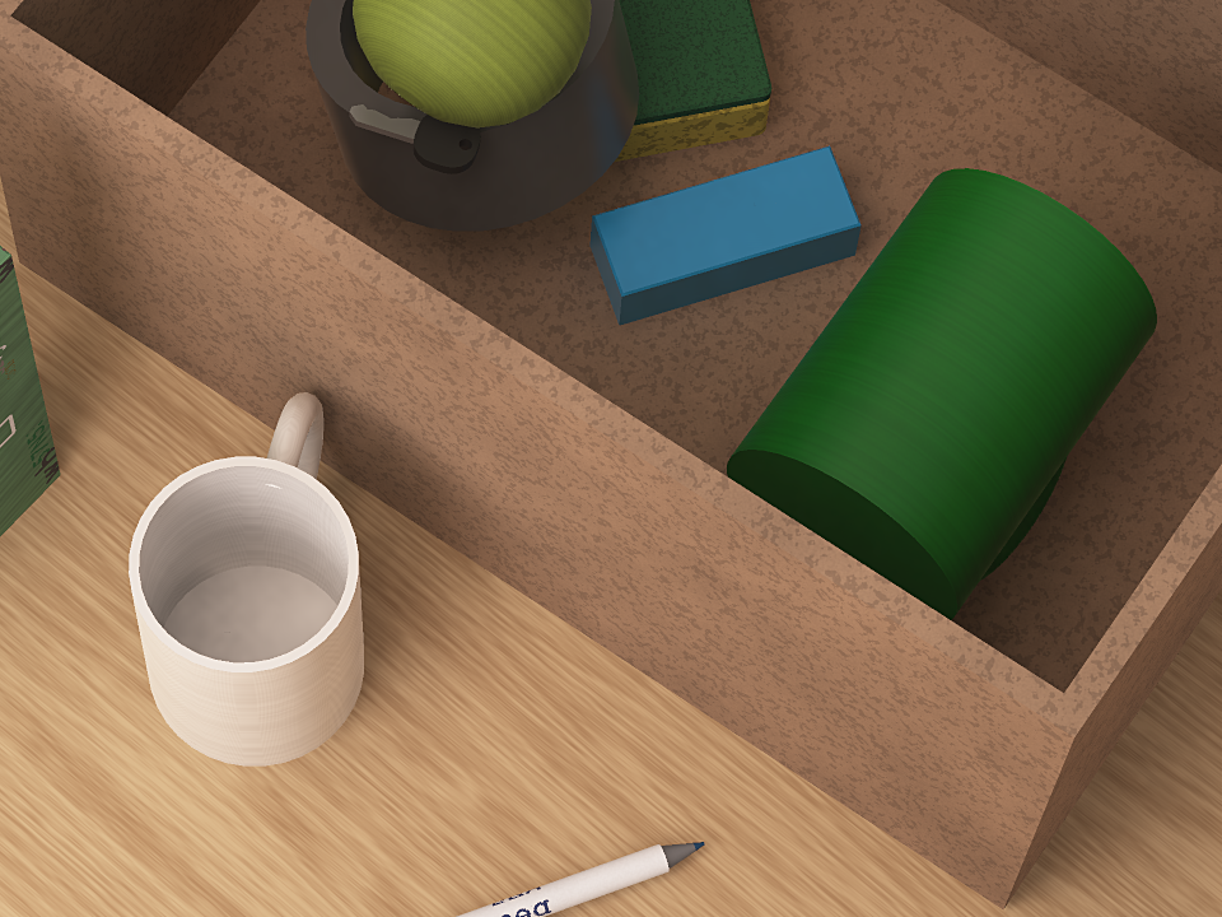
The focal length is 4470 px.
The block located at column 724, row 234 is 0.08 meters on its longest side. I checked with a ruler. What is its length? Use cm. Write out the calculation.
Real span ≈ 8.0 cm (given)
So the length is 8.0 cm.
